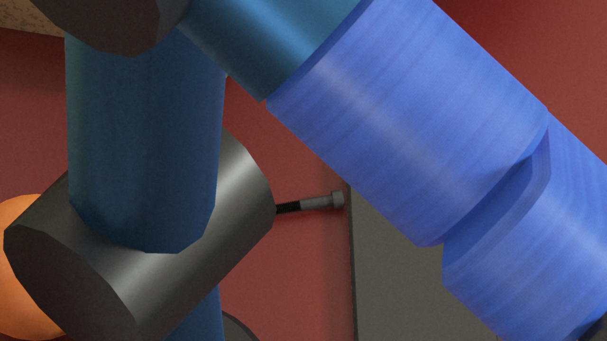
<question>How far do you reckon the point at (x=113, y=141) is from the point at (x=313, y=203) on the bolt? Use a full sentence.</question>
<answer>The distance from the point at (x=313, y=203) on the bolt to the point at (x=113, y=141) is 31 centimeters.</answer>
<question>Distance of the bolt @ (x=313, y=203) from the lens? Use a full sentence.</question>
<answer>The depth of the bolt @ (x=313, y=203) is 107.8 centimeters.</answer>
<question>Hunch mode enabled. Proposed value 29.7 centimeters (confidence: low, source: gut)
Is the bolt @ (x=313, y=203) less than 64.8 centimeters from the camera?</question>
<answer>Nope</answer>
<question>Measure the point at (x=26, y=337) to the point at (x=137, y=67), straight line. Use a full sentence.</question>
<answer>Going straight from the point at (x=26, y=337) to the point at (x=137, y=67) covers 31.2 centimeters.</answer>
